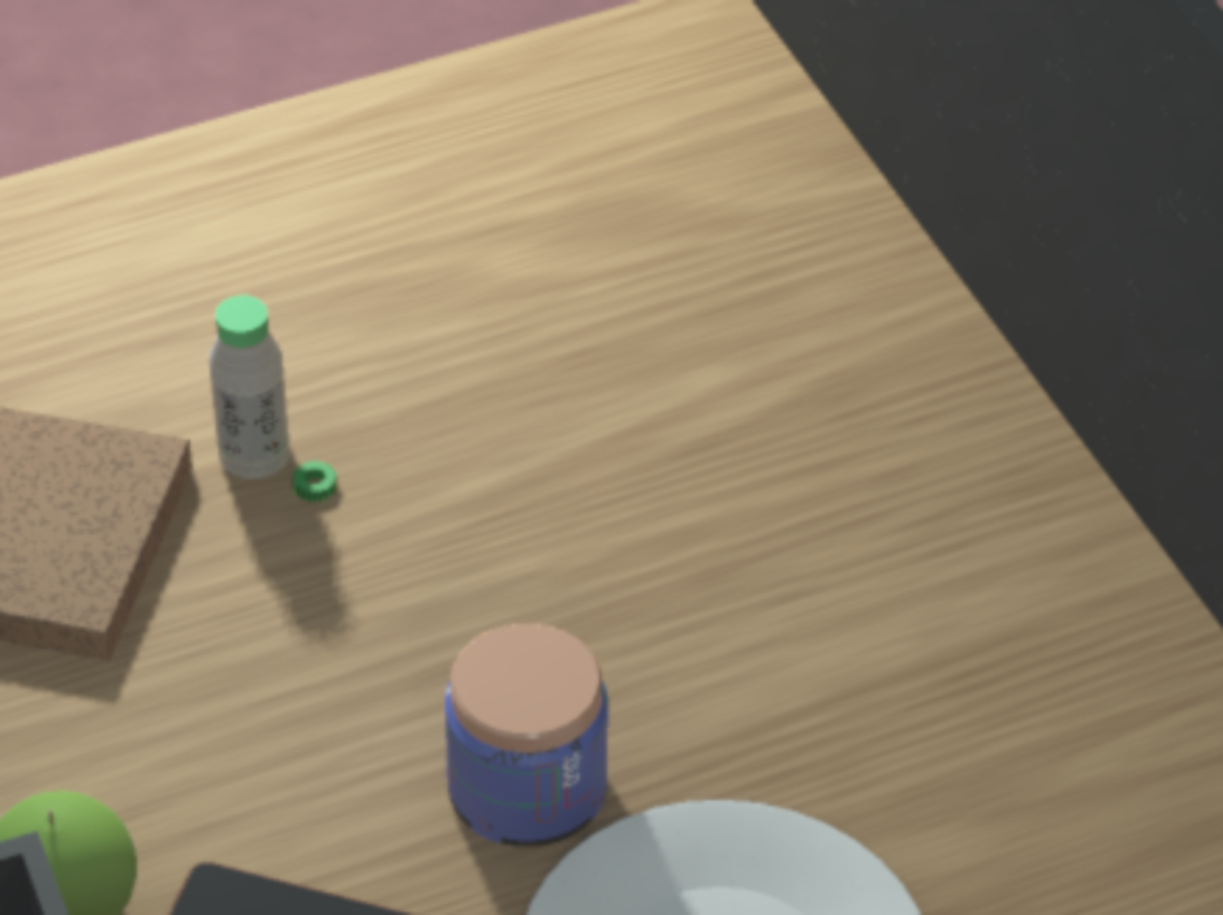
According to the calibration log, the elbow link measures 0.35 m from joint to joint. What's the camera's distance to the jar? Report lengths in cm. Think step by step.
Real span ≈ 11.9 cm
Opposite edges: (526, 625), (526, 846)
Span in the image = 846 − 625 = 221 px
Focal length ≈ 3400 px
Depth = focal length × real span ÷ span in the image = 3400 × 11.9 ÷ 221 = 183.1 cm
